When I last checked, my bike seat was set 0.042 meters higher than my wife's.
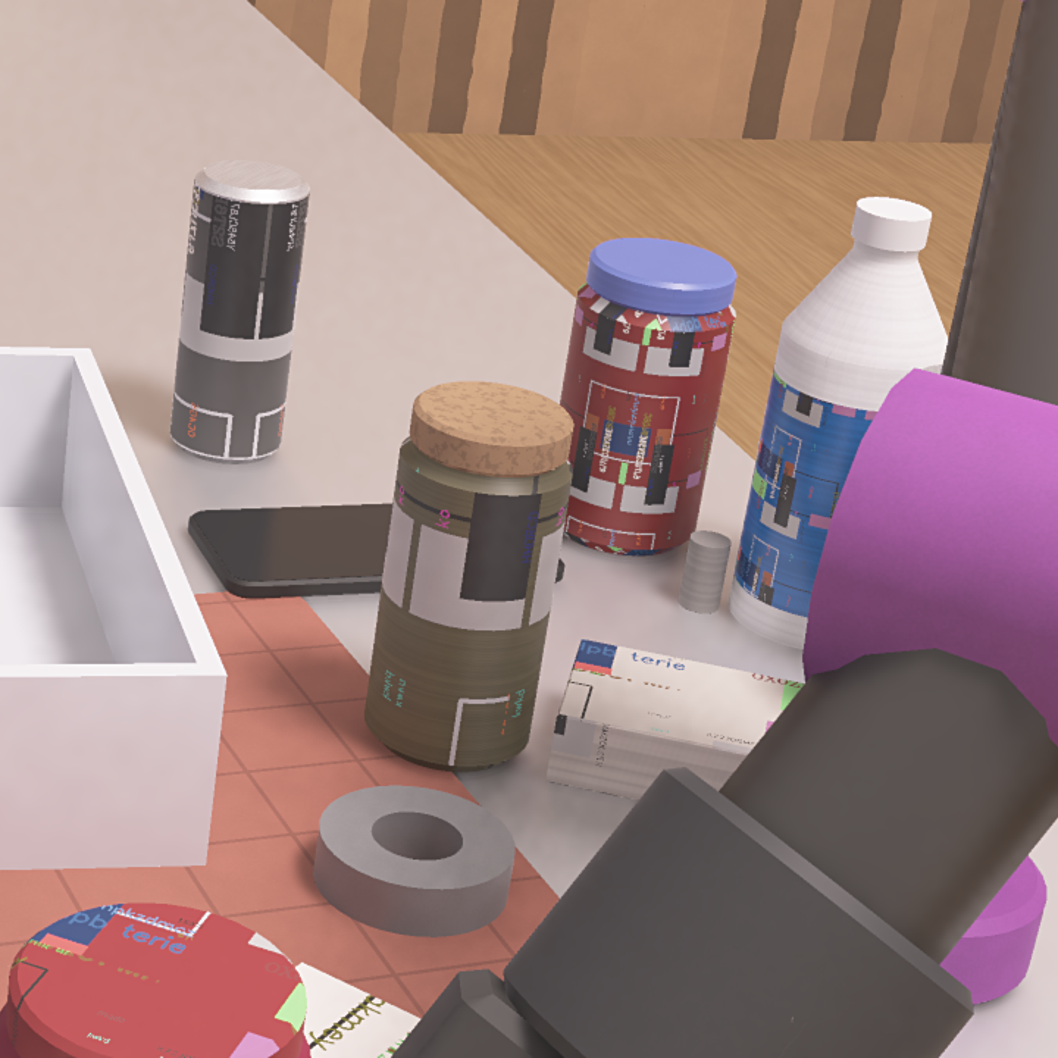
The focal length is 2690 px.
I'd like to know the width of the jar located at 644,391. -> Roughly 0.068 meters
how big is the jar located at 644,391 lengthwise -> Roughly 0.141 meters
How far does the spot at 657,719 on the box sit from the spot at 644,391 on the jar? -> Roughly 0.212 meters
